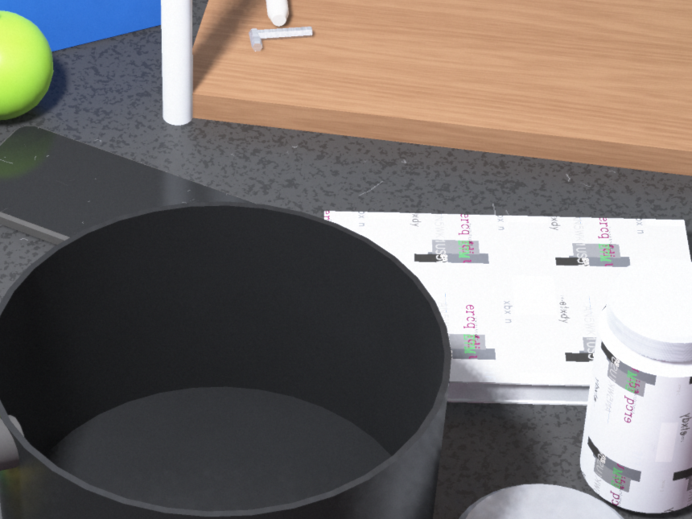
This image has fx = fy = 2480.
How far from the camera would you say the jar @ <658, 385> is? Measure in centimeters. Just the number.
109.9
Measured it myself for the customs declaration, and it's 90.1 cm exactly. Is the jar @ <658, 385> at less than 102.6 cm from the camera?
Yes.
